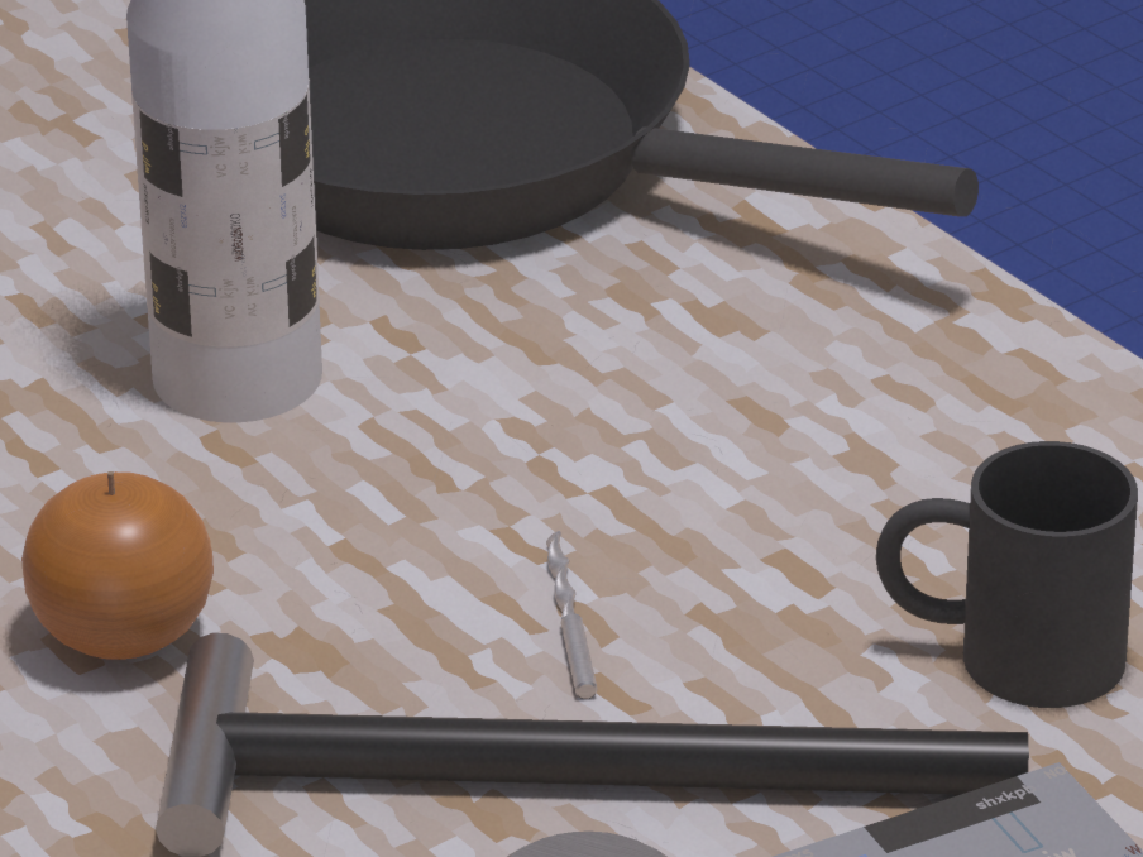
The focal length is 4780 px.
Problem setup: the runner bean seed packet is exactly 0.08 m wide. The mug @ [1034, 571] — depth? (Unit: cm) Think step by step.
True size ≈ 10.2 cm
Opposite edges: (877, 562), (1130, 580)
Size in the image = √((1130 - 877)² + (580 - 562)²) = 254 px
Distance from the camera = focal length · true size / size in the image = 4780 · 10.2 / 254 = 192.0 cm
